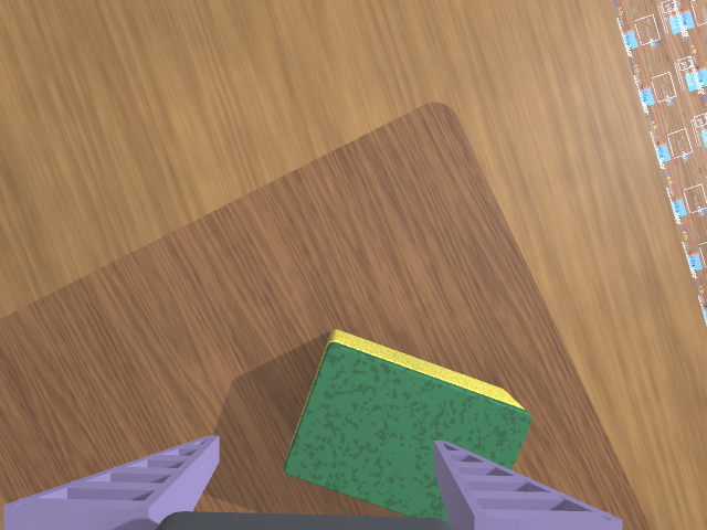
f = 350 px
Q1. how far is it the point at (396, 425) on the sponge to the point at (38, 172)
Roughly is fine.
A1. About 10 inches

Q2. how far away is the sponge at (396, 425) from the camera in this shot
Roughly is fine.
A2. About 7 inches

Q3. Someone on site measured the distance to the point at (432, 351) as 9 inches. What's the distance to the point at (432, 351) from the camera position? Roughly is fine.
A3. 9 inches

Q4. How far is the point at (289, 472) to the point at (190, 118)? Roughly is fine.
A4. About 9 inches

